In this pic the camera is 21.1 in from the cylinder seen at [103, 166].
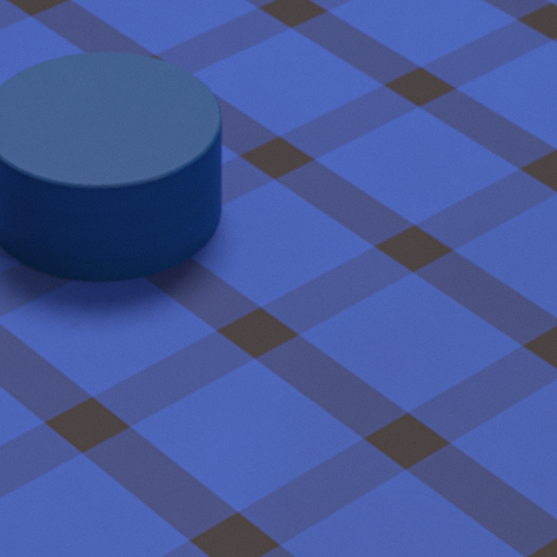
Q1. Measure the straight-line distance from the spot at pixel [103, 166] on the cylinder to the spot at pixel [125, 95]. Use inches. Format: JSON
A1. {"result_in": 1}

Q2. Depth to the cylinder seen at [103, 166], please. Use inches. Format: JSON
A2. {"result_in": 21.1}

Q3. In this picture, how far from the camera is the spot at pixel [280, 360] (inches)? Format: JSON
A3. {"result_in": 20.7}

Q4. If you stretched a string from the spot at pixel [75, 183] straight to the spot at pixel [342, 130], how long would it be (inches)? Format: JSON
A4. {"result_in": 3.2}

